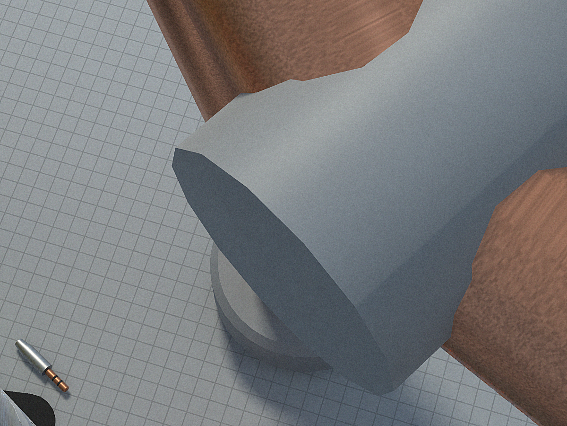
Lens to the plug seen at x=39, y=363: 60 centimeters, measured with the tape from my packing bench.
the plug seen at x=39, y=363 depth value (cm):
60
